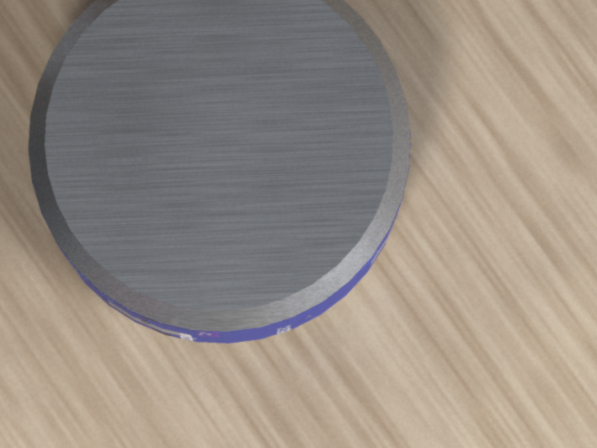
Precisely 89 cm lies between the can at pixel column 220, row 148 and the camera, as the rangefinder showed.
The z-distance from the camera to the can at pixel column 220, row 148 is 89 cm.
